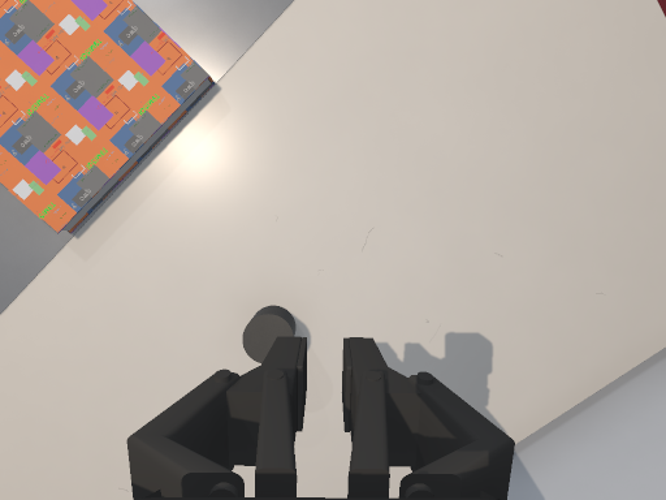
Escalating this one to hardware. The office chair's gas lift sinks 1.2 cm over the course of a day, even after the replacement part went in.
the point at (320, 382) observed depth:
27 cm
